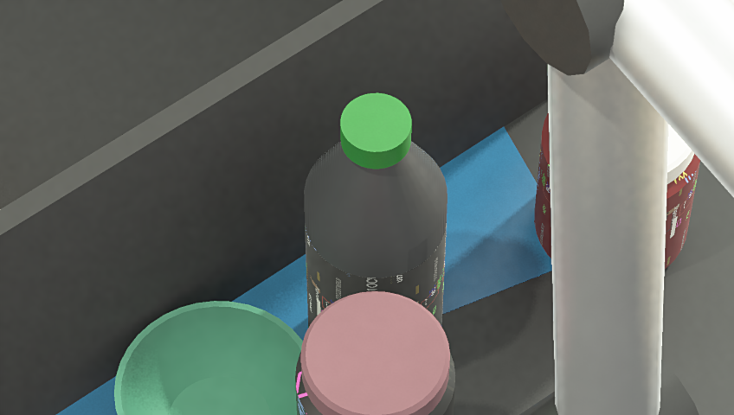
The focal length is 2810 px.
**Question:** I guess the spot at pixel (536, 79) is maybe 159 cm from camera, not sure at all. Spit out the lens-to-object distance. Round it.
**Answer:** 139 cm.

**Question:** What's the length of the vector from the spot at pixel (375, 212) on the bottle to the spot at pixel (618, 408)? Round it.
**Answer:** 15 cm.

